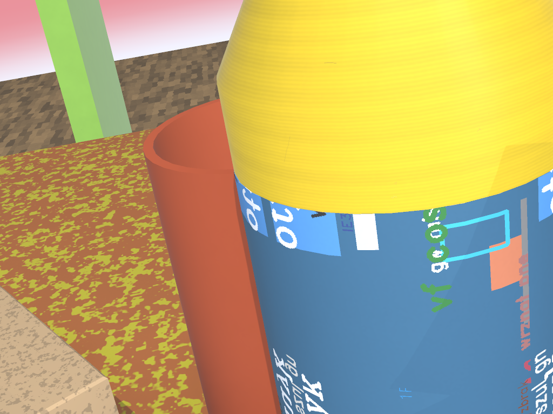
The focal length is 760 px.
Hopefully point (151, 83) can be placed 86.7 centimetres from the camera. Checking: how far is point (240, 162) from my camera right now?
~14.4 centimetres
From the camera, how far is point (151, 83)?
~386.7 centimetres
